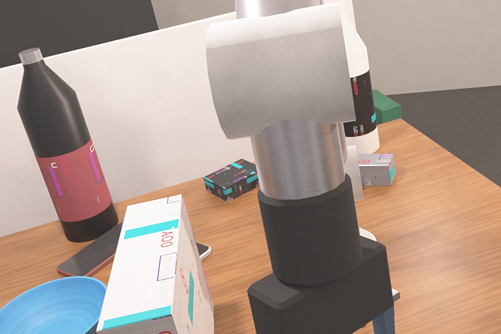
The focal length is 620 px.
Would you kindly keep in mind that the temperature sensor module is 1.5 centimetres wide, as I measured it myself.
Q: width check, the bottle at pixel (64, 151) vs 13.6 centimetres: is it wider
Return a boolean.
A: False
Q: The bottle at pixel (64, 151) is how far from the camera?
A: The camera is 94.5 centimetres from the bottle at pixel (64, 151).
